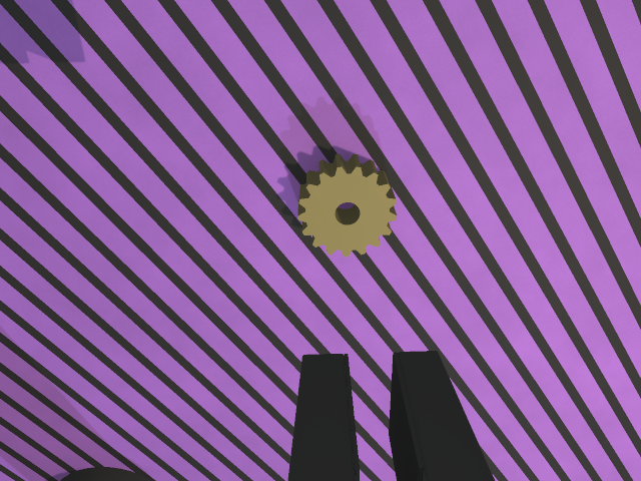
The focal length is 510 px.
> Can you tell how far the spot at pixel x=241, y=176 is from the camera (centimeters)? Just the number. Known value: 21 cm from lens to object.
21
